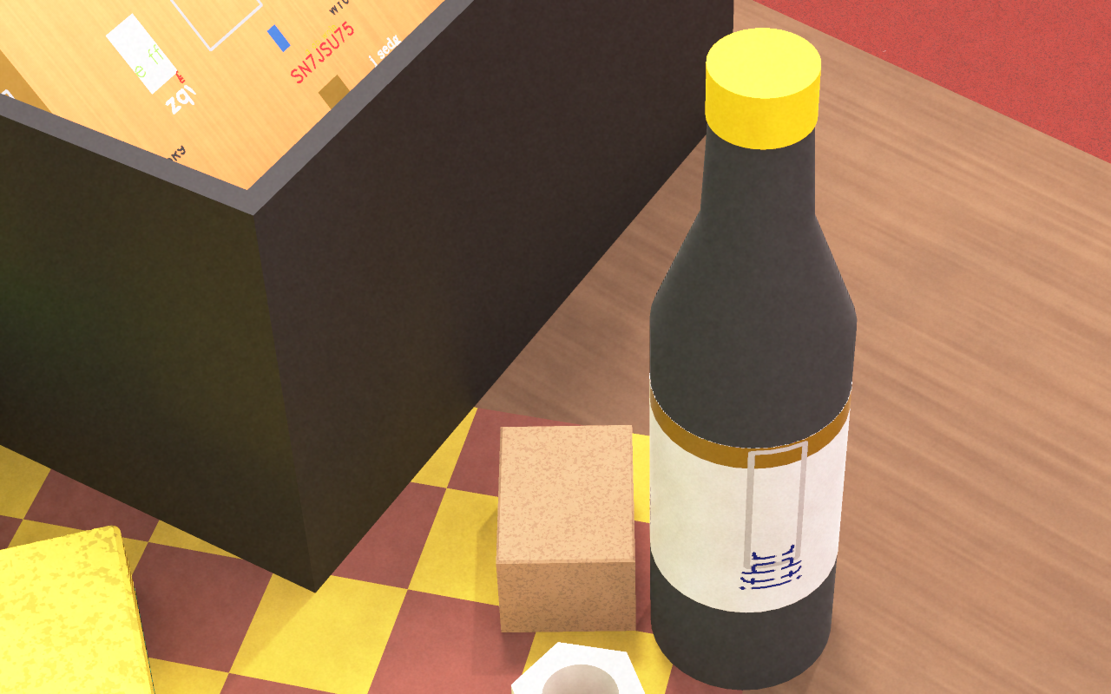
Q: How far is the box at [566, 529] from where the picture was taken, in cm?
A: 74.1 cm
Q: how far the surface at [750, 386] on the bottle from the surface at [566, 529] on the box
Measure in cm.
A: 12.2 cm
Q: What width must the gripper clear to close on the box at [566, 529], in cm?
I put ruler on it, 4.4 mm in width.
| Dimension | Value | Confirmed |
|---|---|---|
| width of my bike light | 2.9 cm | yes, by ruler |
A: Roughly 4.4 cm. The 4.4 mm figure must have the wrong number or unit.
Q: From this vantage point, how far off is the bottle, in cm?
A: 64.1 cm
